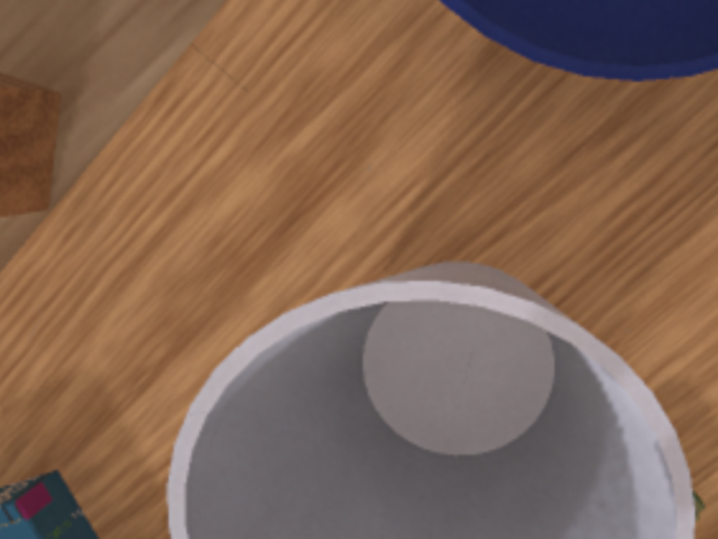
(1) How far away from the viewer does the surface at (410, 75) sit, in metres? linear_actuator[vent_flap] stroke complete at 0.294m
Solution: 0.184m
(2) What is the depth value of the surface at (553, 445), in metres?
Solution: 0.171m
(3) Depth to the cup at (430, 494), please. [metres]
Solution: 0.18m
